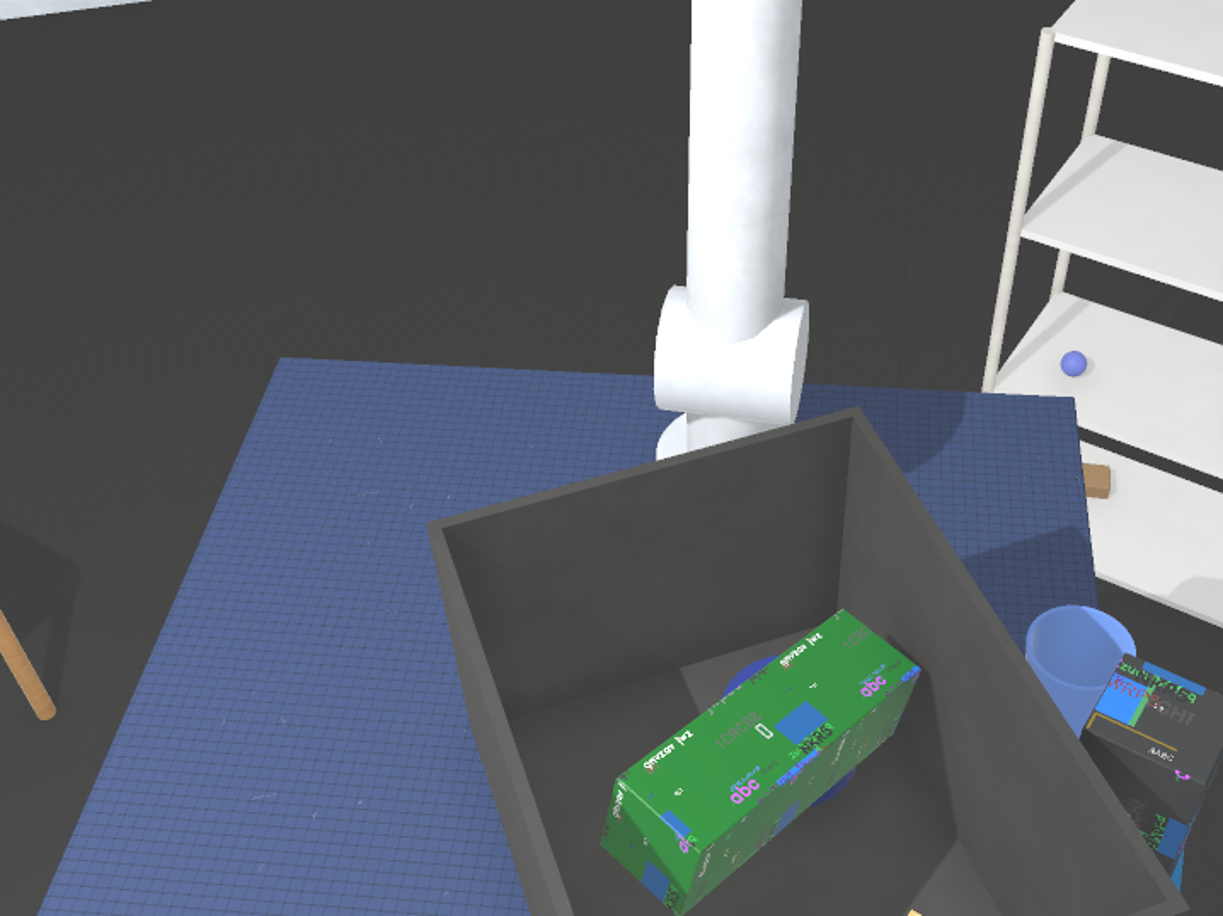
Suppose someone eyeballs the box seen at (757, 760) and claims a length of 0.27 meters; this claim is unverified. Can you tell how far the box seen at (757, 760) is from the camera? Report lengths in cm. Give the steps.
Actual size ≈ 23.0 cm
Endpoints: (625, 867), (886, 642)
Size in pixels = √((886 − 625)² + (867 − 642)²) = 345 px
Focal length ≈ 1490 px
Depth = focal length × actual size / size in pixels = 1490 × 23.0 / 345 = 99.3 cm
